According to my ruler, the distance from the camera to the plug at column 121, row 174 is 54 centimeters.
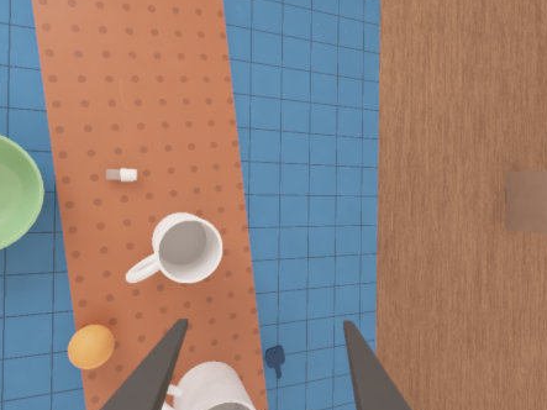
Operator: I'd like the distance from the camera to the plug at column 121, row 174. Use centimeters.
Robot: 54 centimeters
